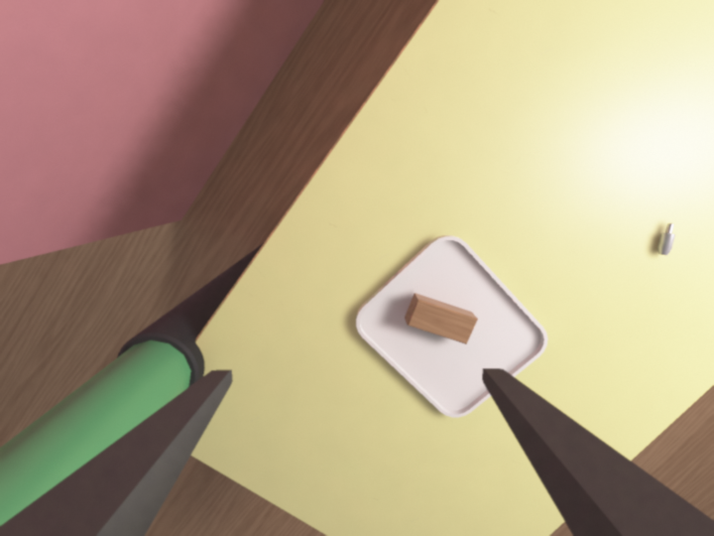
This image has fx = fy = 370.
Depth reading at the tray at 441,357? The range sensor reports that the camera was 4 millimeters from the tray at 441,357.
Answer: Roughly 419 millimeters. The 4 millimeters figure must have the wrong number or unit.
